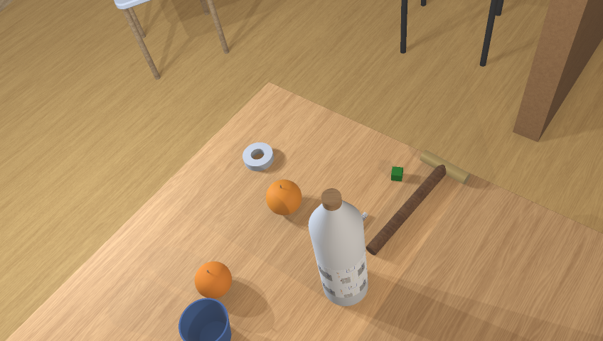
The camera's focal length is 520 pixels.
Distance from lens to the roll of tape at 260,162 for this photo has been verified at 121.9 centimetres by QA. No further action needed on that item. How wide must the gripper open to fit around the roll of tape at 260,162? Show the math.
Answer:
Depth = 121.9 cm (as stated)
Edges: (243, 161), (272, 151)
Span in the image = √((272 - 243)² + (161 - 151)²) = 31 px
Physical span = depth · span in the image / focal length = 121.9 · 31 / 520 = 7.3 cm
